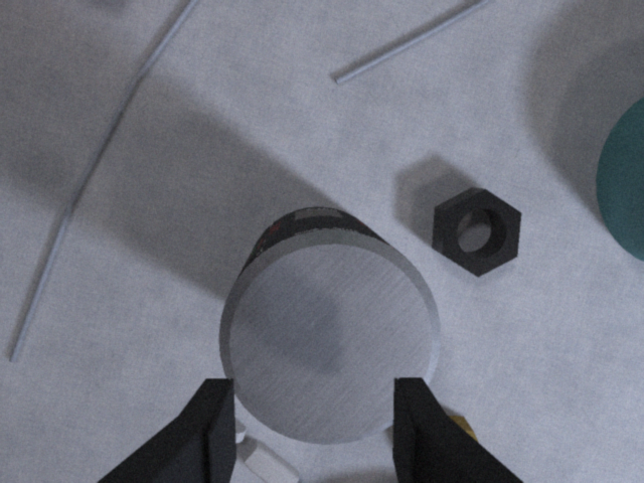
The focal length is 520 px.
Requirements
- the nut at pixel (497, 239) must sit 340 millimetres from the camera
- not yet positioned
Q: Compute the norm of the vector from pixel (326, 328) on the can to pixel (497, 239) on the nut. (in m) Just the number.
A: 0.137
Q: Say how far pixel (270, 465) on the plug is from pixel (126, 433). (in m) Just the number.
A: 0.081
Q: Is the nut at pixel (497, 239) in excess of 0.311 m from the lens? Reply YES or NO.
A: NO
